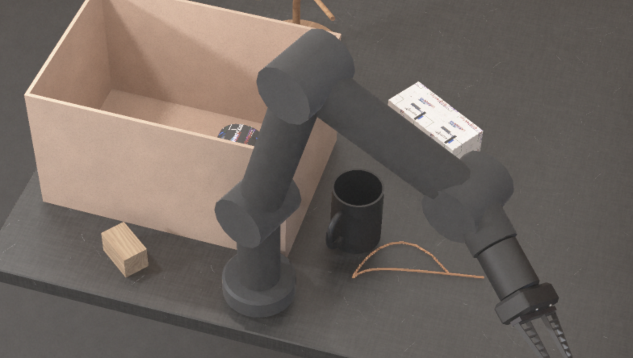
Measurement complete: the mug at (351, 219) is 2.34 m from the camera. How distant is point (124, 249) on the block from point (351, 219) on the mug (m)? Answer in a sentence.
Measured in 3D, the distance from point (351, 219) on the mug to point (124, 249) on the block is 0.37 m.
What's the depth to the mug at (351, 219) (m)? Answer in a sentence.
The distance from the camera to the mug at (351, 219) is 2.34 m.
